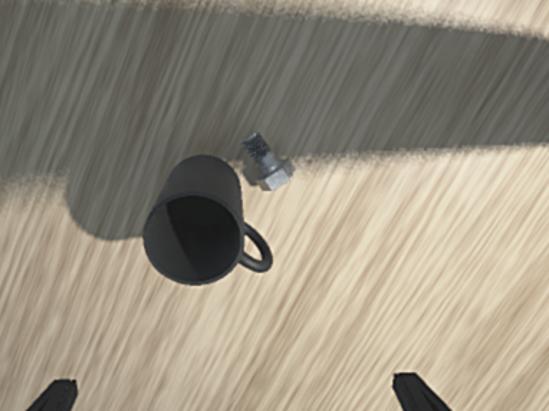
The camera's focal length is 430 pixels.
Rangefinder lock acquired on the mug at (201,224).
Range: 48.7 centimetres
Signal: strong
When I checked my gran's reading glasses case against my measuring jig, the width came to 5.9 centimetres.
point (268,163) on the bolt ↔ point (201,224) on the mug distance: 10.9 centimetres
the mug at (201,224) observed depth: 48.7 centimetres
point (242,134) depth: 46.2 centimetres
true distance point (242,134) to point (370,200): 16.4 centimetres
